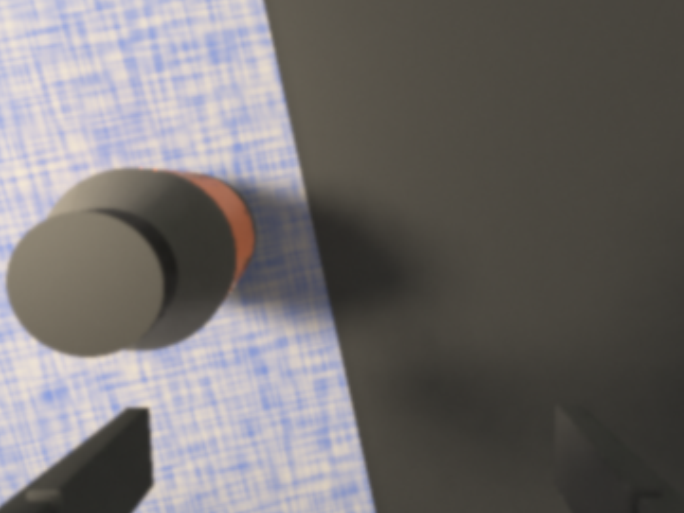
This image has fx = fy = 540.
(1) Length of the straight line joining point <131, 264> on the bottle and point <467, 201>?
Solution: Just about 0.151 m.
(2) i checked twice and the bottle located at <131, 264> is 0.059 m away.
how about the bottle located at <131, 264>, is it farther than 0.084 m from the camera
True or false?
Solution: False.
